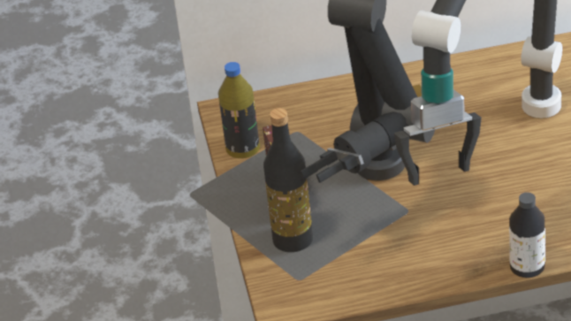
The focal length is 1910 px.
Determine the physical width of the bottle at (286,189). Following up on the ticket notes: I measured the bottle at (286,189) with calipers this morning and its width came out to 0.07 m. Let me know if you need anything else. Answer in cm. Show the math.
Actual size ≈ 7.0 cm (from the question)
No estimate is needed, so the answer is 7.0 cm.
